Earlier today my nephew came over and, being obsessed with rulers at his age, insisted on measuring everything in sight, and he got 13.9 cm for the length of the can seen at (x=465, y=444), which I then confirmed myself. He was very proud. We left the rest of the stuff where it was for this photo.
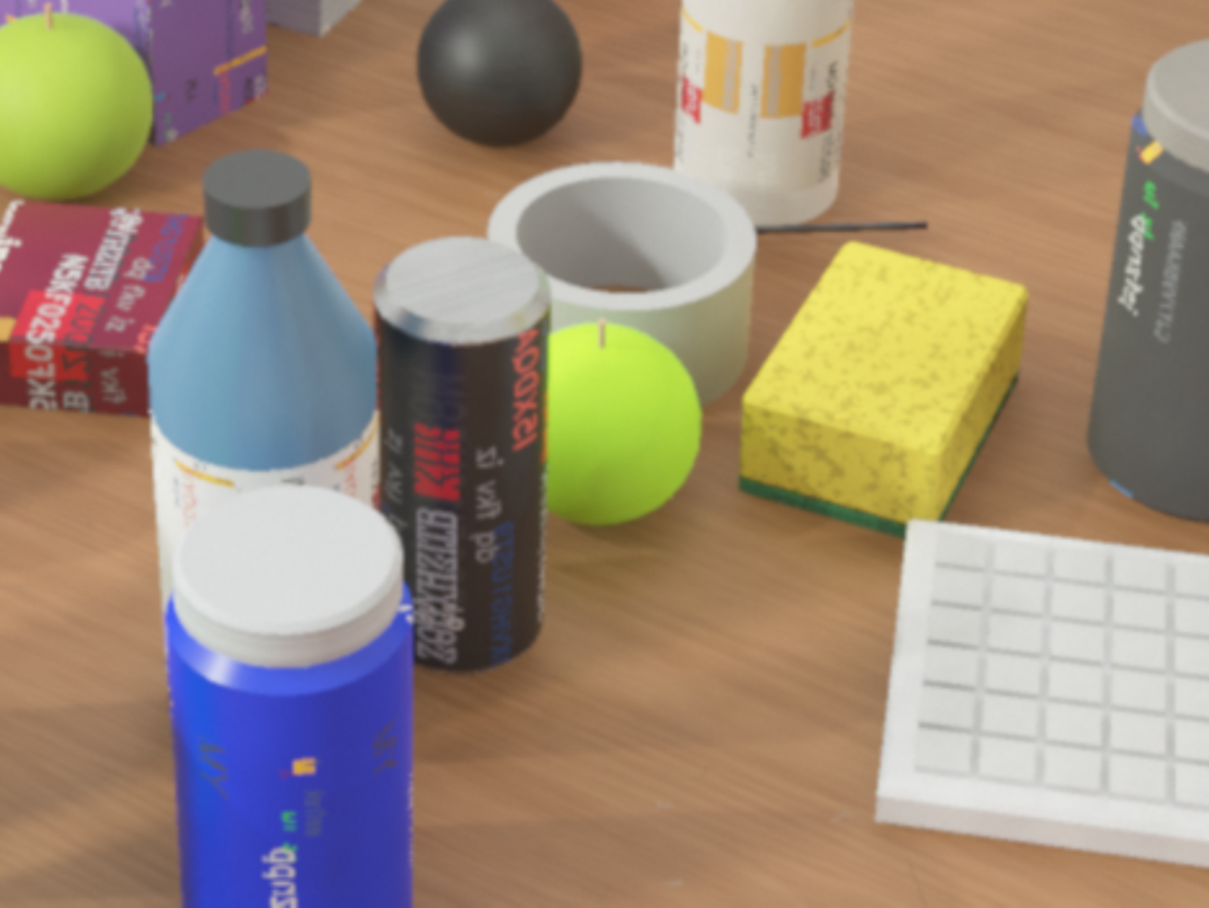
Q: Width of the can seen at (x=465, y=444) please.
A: approx. 5 cm
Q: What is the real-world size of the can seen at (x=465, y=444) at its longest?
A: 13.9 cm
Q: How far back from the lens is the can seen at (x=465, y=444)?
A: approx. 88.8 cm
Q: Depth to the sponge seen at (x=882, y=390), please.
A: approx. 100.4 cm
